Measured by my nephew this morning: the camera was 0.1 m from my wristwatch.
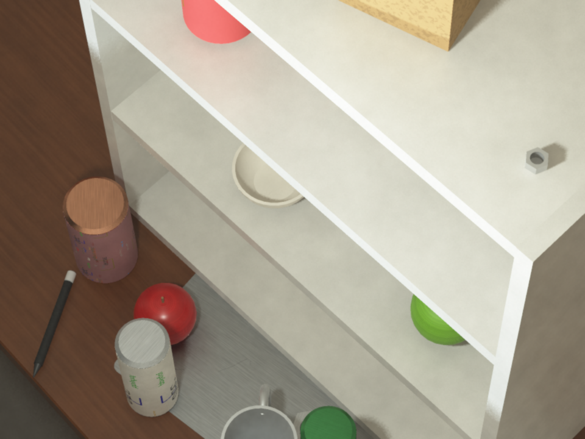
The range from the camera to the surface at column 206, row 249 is 2.1 m.
